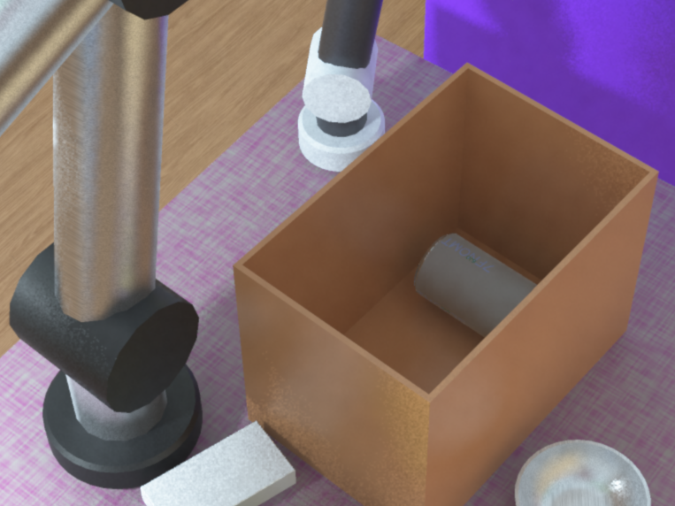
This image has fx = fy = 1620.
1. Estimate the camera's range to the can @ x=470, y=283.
~147 centimetres
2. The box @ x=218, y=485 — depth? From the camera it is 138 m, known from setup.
About 138 centimetres, going by the photo. Is 138 m a typo?
